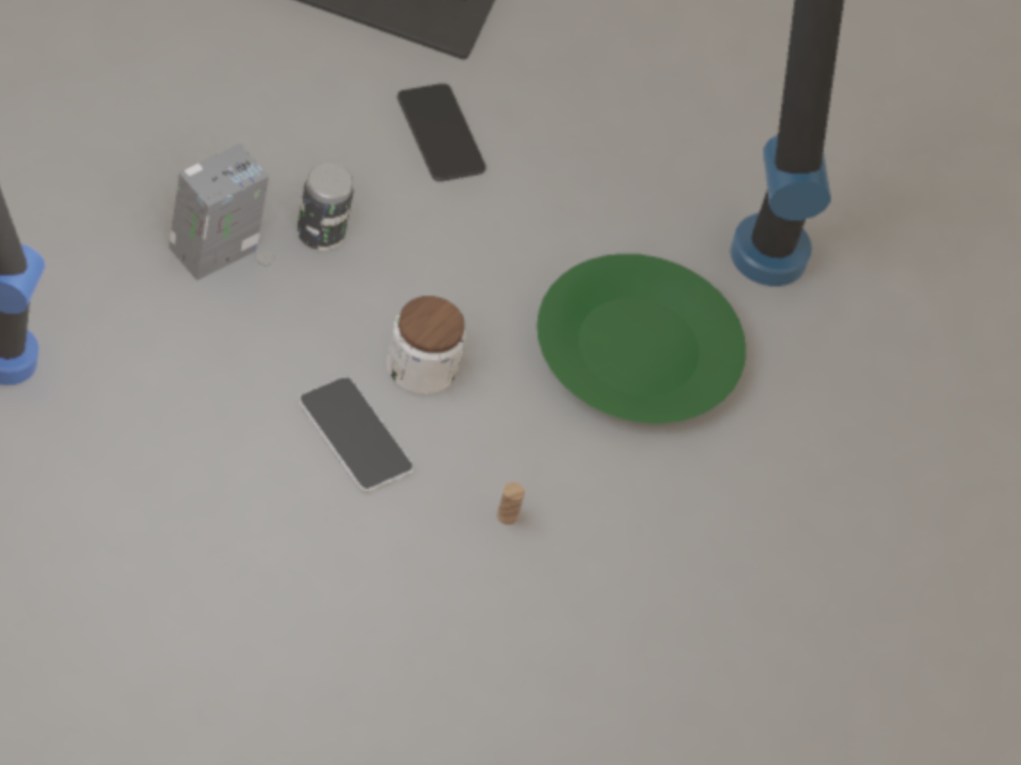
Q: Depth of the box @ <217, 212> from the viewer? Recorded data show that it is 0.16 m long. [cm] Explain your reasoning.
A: Physical size = 16.0 cm (from the question)
Endpoints: (209, 273), (227, 148)
Apparent size = √((227 - 209)² + (273 - 148)²) = 126 px
Focal length ≈ 3700 px
Depth = focal length × physical size / apparent size = 3700 × 16.0 / 126 = 469.8 cm
